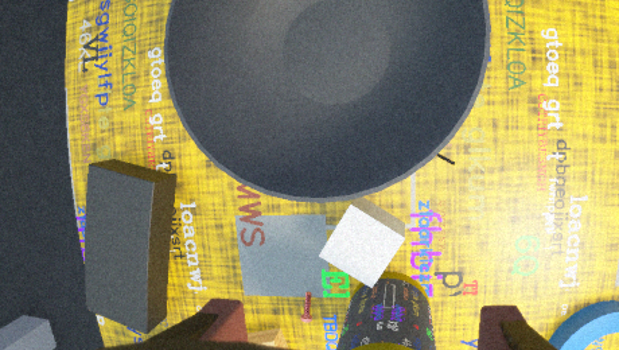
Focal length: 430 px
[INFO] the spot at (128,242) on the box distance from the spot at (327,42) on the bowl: 22.1 cm
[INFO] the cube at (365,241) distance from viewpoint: 28.5 cm
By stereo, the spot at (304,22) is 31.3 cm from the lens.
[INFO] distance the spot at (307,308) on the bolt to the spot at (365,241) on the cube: 9.3 cm
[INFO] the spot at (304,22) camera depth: 31.3 cm
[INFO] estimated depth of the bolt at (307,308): 34 cm
